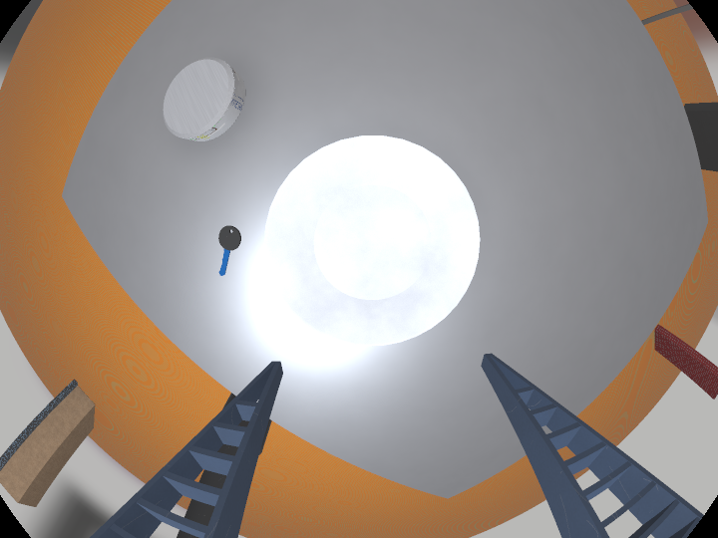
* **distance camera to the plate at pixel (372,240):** 9.8 in
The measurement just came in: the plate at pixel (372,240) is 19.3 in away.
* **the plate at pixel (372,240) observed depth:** 19.3 in
